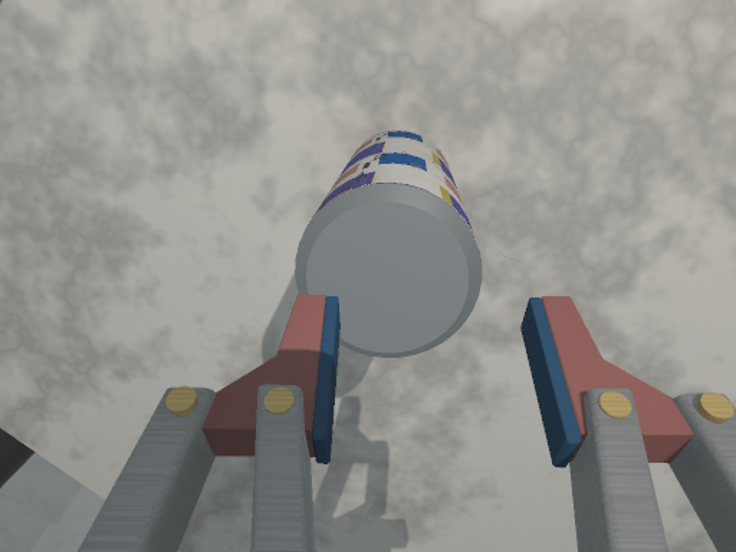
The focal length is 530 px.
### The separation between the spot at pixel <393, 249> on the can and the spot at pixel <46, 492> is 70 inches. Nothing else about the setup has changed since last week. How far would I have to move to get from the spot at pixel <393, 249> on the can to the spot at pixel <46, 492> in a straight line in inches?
70 inches

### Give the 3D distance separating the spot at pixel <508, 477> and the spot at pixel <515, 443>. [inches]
1.1 inches

